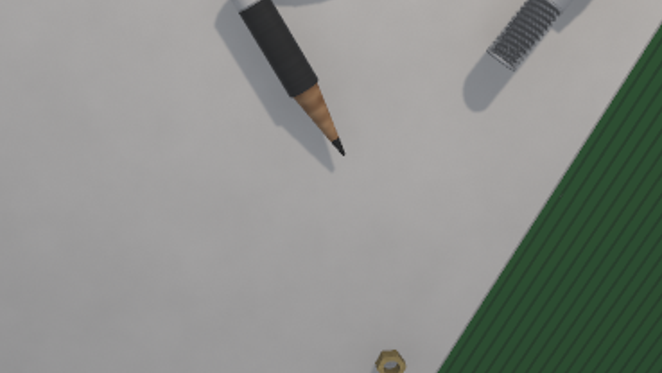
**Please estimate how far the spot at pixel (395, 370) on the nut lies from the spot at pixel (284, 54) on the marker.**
171 mm

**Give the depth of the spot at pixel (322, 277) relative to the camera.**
407 mm

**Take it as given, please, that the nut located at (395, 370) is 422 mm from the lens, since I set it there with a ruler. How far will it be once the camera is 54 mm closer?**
368 mm

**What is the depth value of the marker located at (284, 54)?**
357 mm

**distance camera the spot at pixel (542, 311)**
1212 mm

